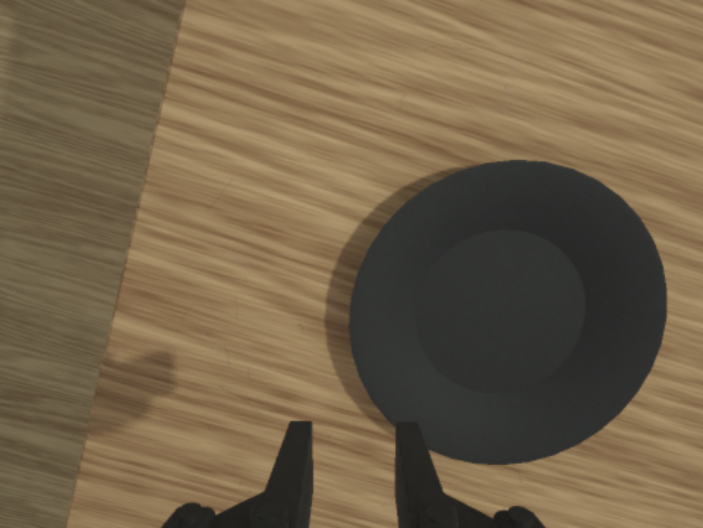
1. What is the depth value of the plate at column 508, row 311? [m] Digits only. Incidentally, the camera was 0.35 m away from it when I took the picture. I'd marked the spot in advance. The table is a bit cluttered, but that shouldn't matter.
0.35
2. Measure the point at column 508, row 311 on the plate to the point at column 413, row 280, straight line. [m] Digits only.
0.067
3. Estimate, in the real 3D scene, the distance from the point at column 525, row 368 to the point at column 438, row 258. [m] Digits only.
0.097
